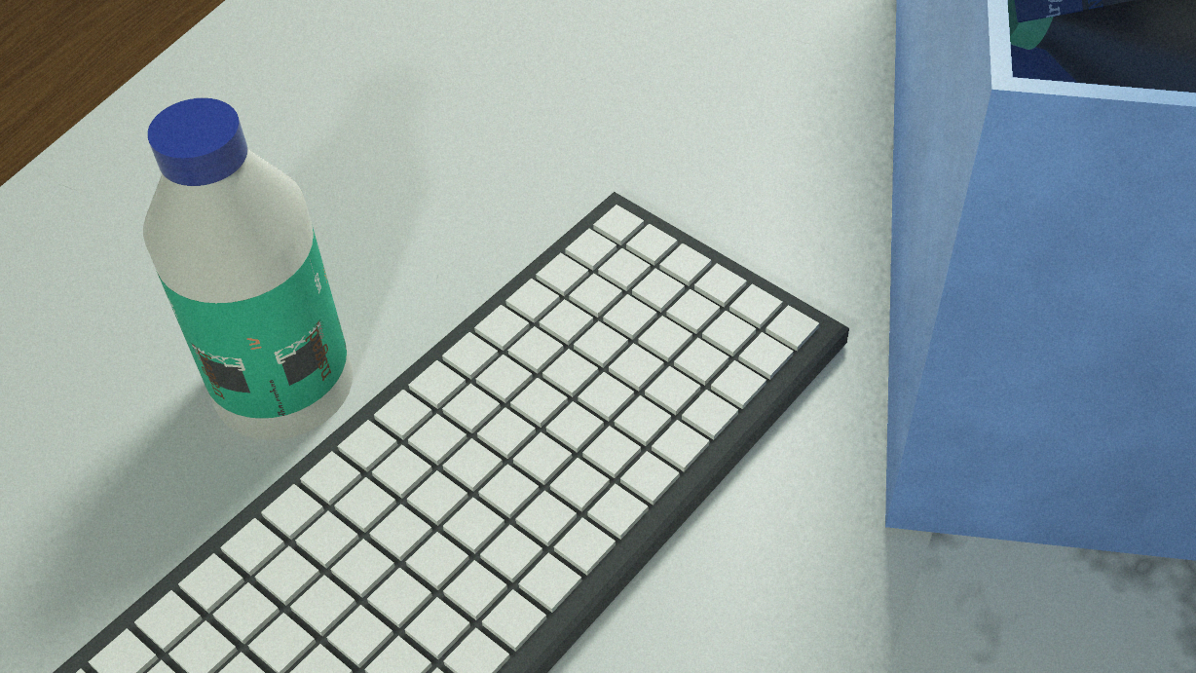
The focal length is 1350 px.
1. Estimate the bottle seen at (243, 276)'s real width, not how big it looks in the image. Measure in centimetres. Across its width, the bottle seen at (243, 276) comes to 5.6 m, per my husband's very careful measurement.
That 5.6 m doesn't fit this picture. I'd estimate 5.6 cm.
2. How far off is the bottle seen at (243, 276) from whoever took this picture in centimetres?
47.2 cm
